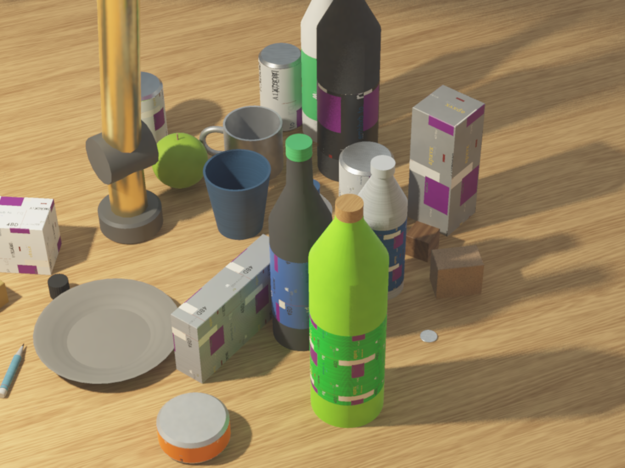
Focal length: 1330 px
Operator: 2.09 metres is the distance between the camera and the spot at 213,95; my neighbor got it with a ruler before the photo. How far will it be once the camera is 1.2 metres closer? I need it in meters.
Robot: 0.89 metres
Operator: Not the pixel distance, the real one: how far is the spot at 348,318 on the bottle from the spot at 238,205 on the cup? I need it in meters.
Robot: around 0.37 metres
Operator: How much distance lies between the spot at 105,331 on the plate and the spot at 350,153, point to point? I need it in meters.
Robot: around 0.4 metres
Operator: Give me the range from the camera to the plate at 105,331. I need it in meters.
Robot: around 1.69 metres
